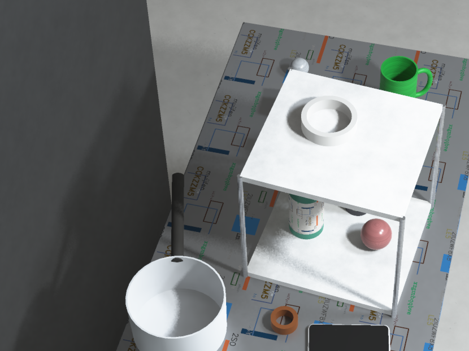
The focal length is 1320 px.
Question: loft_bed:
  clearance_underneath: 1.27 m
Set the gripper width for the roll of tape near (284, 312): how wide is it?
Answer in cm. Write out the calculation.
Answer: Depth ≈ 228.5 cm
Opposite edges: (270, 320), (297, 320)
Apparent size = 297 - 270 = 27 px
True size = depth · apparent size / focal length = 228.5 · 27 / 1320 = 4.7 cm
